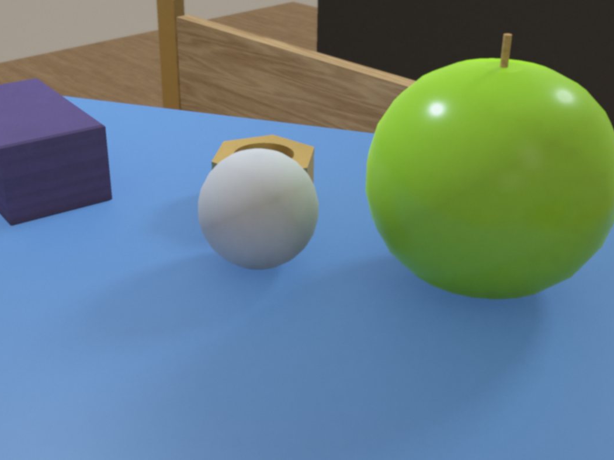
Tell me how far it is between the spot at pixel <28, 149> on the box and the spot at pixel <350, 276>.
~13.2 centimetres.
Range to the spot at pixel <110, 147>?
~41.5 centimetres.
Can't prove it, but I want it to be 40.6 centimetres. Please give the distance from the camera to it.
~41.5 centimetres.
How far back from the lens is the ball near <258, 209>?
~28.8 centimetres.
